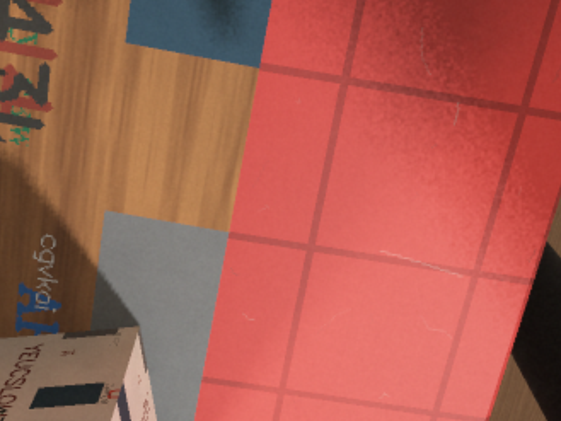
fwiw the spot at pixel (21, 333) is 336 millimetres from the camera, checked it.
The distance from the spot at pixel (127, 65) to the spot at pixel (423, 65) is 107 millimetres.
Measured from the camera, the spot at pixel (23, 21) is 294 millimetres away.
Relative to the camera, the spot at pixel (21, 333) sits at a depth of 336 millimetres.
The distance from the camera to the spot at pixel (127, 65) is 299 millimetres.
